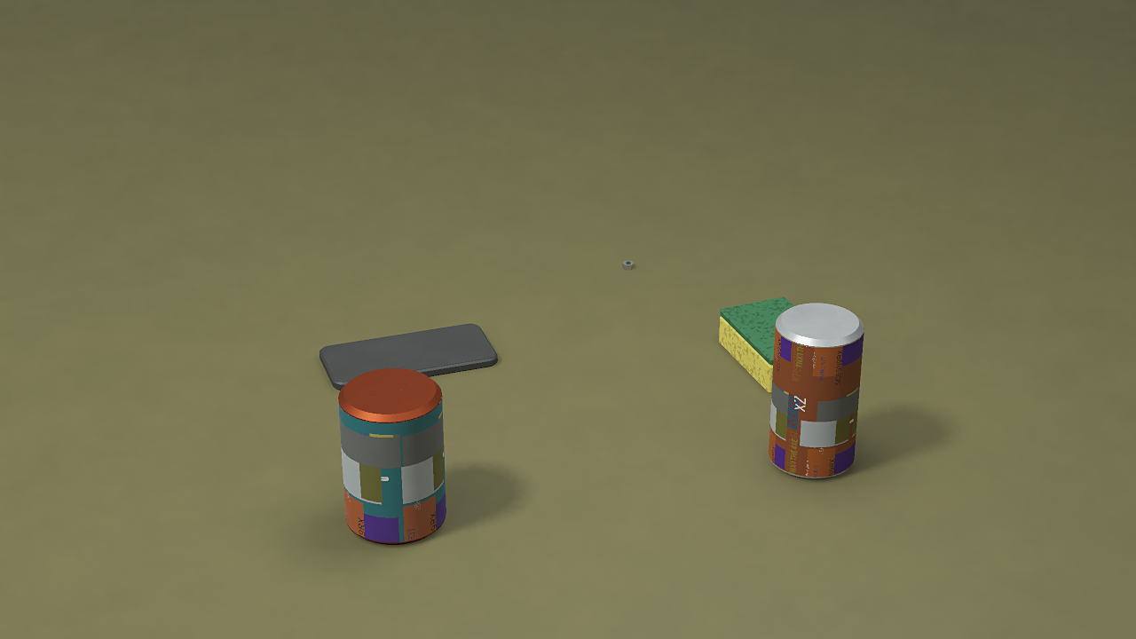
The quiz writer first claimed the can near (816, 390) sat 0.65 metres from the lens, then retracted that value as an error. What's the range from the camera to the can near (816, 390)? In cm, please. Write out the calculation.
Real size ~ 13.3 cm
Endpoints: (808, 478), (821, 304)
Size in the image = sqrt((821 - 808)**2 + (478 - 304)**2) = 174 px
Focal length ~ 2010 px
Depth = focal length * real size / size in the image = 2010 * 13.3 / 174 = 153.6 cm
